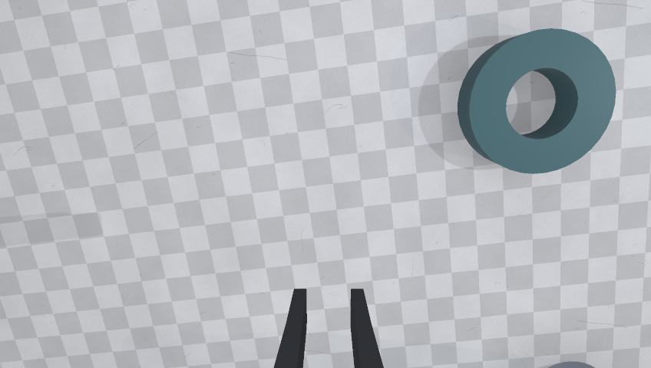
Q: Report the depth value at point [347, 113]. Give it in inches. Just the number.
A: 7.9
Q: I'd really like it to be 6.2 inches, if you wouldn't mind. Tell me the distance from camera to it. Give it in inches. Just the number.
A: 7.9
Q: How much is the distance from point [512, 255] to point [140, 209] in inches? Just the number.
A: 8.2
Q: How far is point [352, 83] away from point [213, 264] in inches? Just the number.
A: 5
